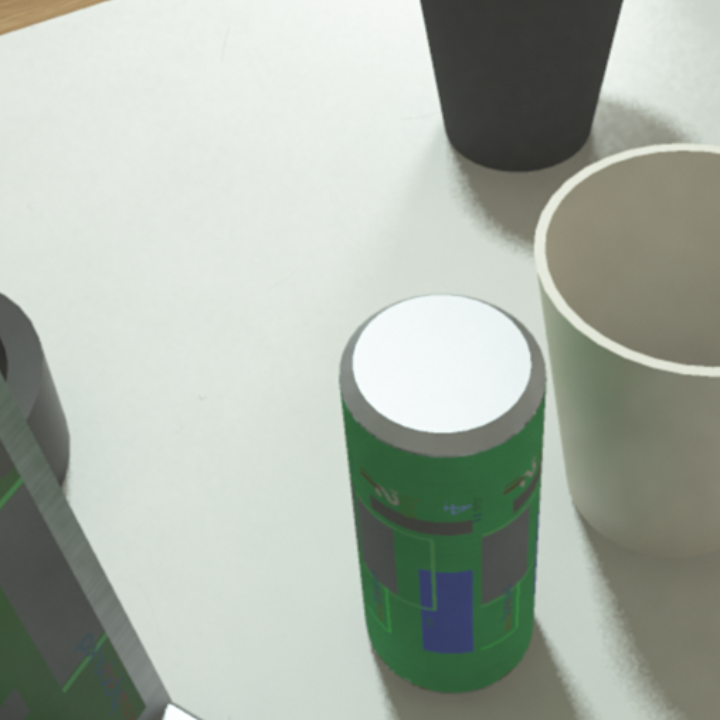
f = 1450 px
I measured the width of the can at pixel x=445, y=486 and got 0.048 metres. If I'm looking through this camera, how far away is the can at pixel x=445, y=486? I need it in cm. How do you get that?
True span ≈ 4.8 cm (as stated)
Opposite edges: (352, 493), (540, 493)
Apparent span = 540 - 352 = 188 px
Depth = focal length × true span / apparent span = 1450 × 4.8 / 188 = 37.0 cm
